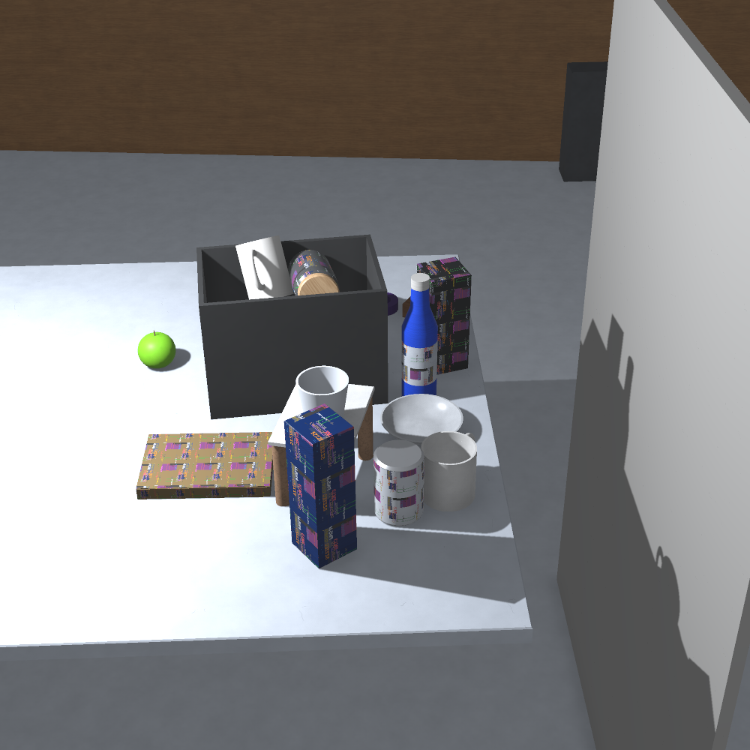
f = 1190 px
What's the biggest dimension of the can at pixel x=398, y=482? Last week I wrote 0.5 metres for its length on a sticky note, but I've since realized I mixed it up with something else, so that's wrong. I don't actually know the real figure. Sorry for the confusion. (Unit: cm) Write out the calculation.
Depth ≈ 175.6 cm
Edges: (399, 439), (399, 525)
Size in the image = 525 - 439 = 86 px
Real size = depth × size in the image / focal length = 175.6 × 86 / 1190 = 12.7 cm
